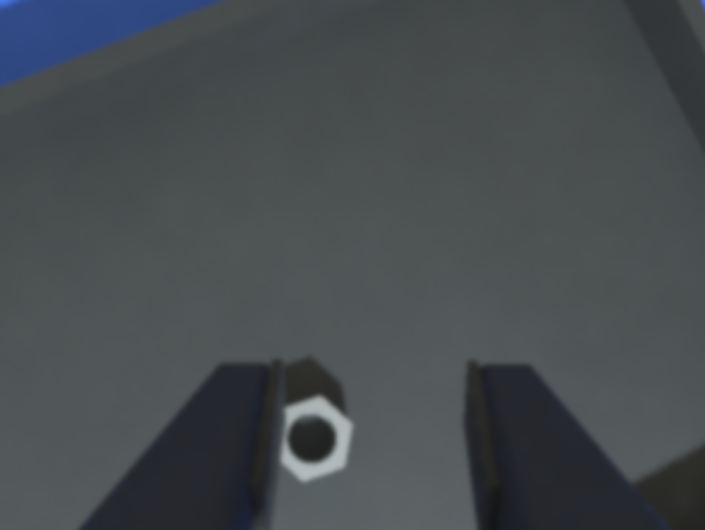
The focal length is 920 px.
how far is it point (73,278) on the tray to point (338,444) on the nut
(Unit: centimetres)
7 centimetres

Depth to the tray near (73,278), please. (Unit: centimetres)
20.6 centimetres

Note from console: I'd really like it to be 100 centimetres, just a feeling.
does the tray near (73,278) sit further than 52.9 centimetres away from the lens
nope

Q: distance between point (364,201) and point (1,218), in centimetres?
8.2 centimetres

